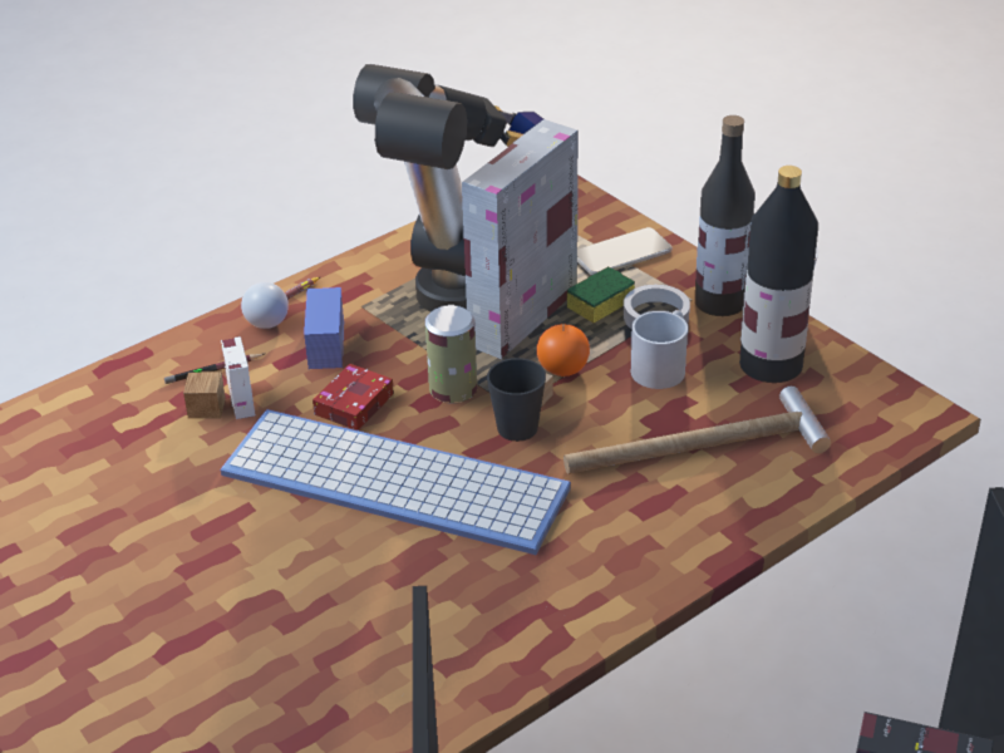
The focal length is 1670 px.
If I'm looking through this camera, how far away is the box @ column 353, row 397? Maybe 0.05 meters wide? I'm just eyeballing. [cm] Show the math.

Actual size ≈ 9.1 cm
Edge pixels: (330, 420), (375, 374)
Apparent size = √((375 − 330)² + (420 − 374)²) = 64 px
Depth = focal length × actual size / apparent size = 1670 × 9.1 / 64 = 237.5 cm
